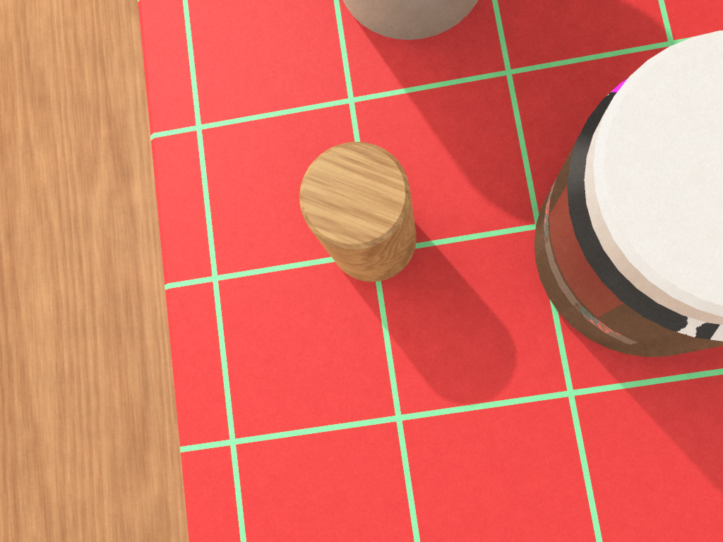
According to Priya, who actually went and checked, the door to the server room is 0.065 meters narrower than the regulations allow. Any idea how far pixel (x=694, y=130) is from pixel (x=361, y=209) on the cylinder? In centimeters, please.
8.8

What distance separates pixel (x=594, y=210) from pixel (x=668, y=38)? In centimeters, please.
13.2

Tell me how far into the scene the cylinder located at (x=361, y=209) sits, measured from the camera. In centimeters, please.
20.9

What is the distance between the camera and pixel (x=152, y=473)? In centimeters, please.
105.2

